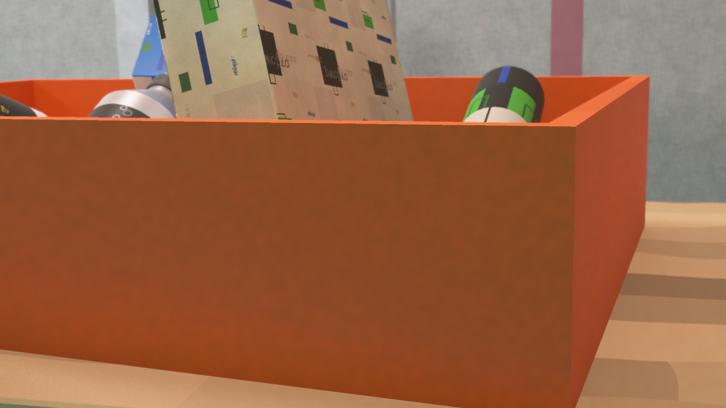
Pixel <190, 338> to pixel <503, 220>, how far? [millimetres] 162
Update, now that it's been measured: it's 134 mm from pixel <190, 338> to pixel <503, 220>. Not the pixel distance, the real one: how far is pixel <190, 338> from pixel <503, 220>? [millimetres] 134
